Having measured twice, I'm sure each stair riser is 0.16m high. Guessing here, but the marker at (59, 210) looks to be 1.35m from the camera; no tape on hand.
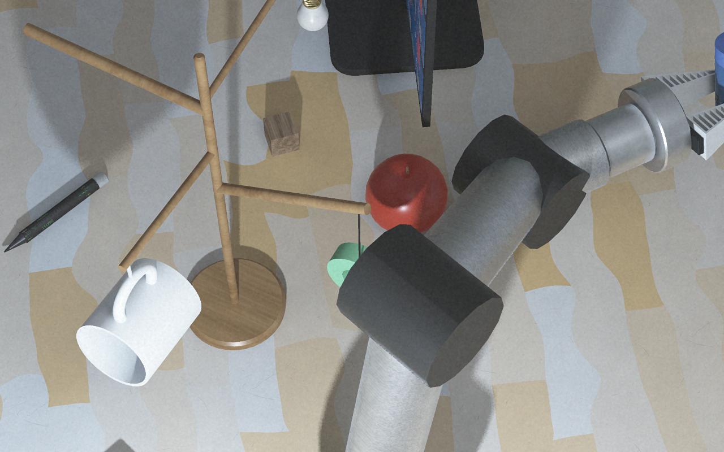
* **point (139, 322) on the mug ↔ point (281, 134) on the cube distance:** 0.4m.
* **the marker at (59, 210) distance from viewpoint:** 1.66m.
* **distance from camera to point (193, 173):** 1.36m.
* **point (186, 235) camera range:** 1.66m.
